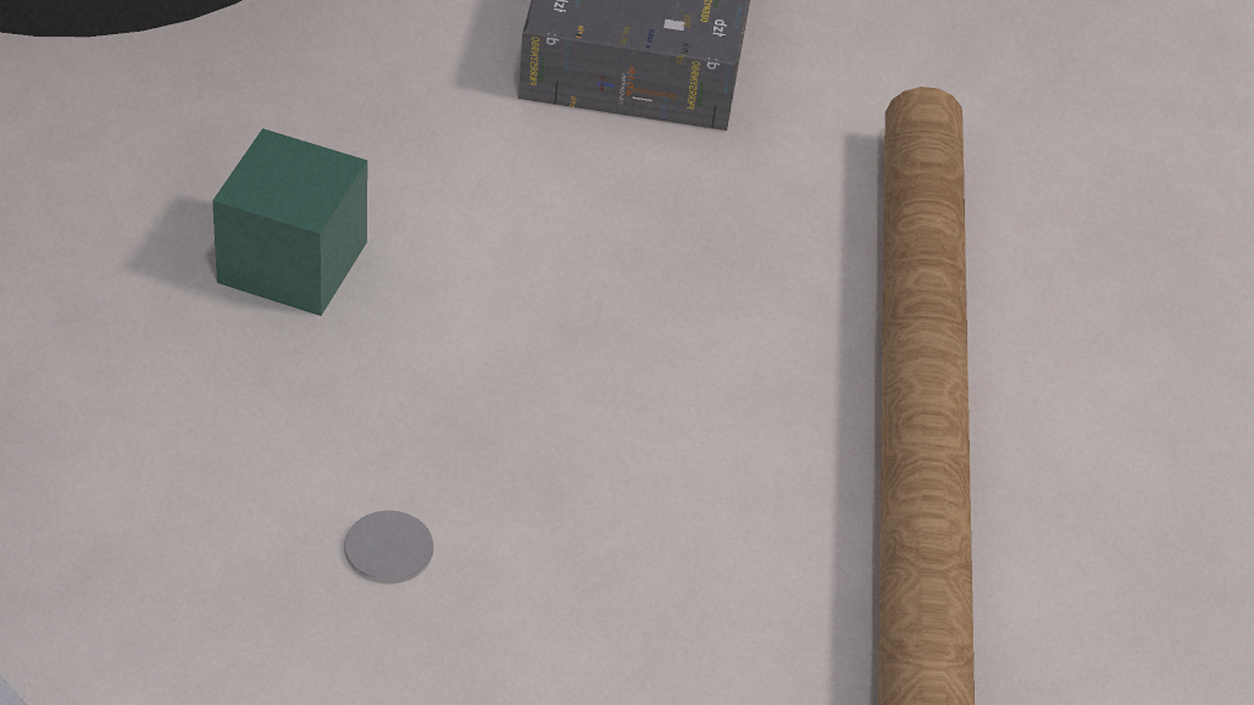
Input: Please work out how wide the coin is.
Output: 0.024 metres.
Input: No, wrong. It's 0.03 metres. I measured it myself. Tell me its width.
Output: 0.03 metres.
